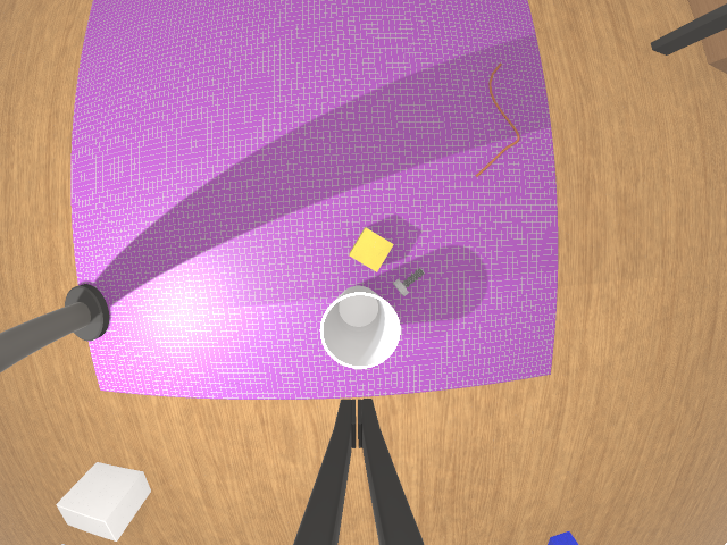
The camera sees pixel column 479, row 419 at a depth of 138.4 centimetres.
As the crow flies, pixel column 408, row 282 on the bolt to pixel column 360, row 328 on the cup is 8.7 centimetres.
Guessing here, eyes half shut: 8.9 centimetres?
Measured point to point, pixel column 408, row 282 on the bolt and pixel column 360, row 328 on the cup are 8.7 centimetres apart.
